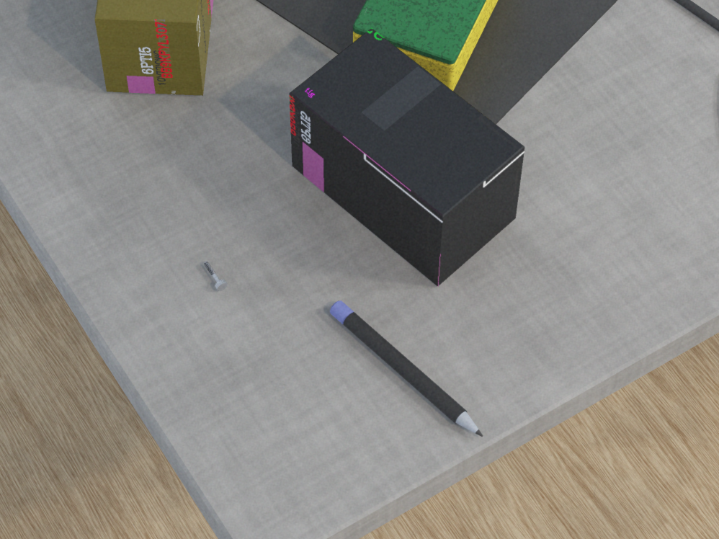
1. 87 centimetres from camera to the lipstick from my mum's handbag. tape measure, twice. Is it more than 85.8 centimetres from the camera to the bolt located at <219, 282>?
Yes.
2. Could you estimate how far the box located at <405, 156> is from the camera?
Roughly 115 centimetres.
